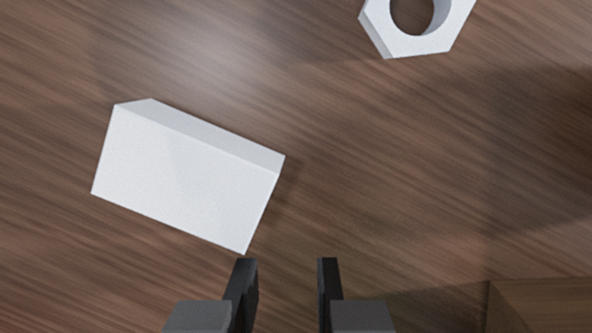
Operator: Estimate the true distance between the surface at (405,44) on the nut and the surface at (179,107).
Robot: 0.092 metres
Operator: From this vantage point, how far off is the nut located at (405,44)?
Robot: 0.116 metres
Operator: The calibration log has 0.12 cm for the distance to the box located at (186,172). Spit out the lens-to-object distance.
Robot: I think there's been a mix-up: it looks like 0.12 metres, not 0.12 cm.
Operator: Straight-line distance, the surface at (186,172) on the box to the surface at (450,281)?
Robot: 0.129 metres
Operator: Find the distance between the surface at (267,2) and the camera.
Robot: 0.13 metres
